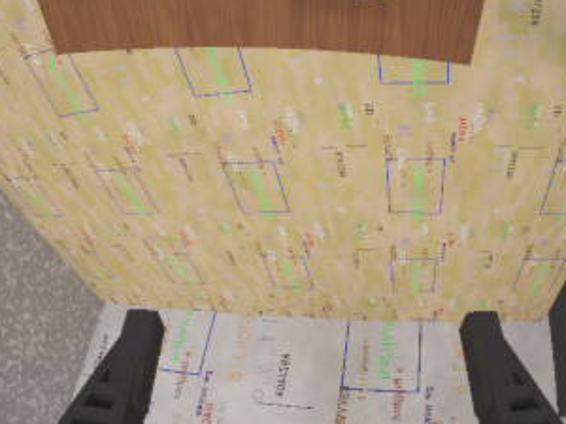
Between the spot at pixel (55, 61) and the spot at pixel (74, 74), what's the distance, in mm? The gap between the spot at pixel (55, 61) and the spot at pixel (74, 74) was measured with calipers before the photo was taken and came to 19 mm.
19 mm.

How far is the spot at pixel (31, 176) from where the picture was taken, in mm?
437 mm.

